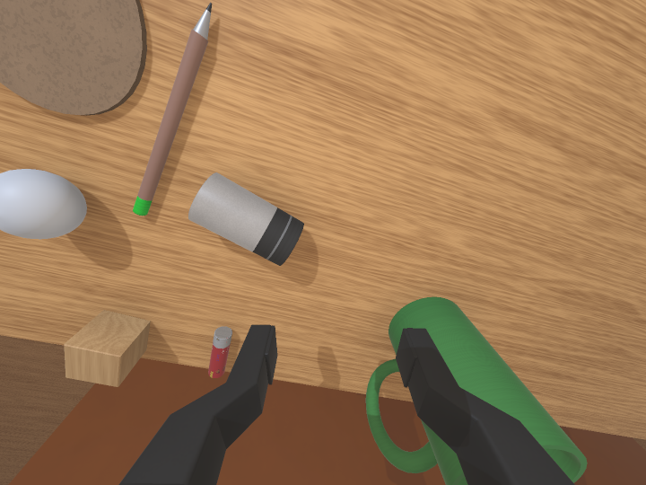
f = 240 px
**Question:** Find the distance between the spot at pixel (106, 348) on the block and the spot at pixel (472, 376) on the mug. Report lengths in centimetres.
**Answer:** 24.5 cm.

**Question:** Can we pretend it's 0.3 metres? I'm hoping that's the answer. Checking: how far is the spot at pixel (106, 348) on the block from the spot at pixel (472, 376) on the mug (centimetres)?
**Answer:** 24.5 cm.

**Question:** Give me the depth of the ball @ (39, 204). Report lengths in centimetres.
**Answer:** 12.5 cm.

